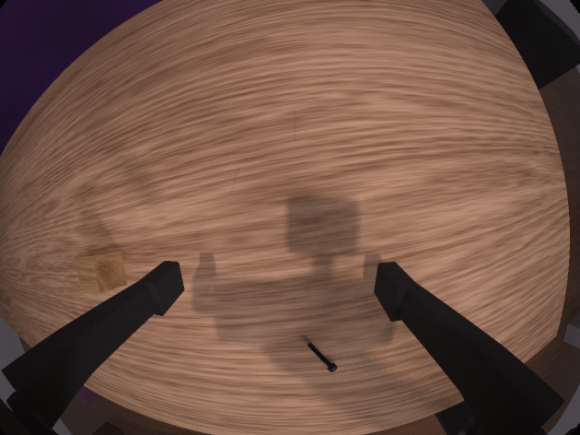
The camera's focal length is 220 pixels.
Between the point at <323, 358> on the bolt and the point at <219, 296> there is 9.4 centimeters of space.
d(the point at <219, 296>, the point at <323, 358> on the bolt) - 9.4 centimeters
